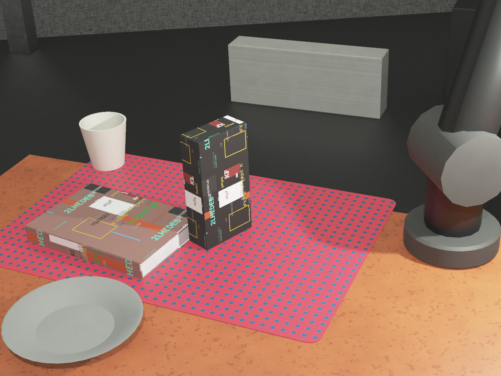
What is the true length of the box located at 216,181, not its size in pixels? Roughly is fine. Approx. 18 cm
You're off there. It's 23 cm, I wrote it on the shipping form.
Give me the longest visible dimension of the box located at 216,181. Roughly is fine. 23 cm
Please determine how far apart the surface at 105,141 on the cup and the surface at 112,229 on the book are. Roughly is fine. Approx. 30 cm
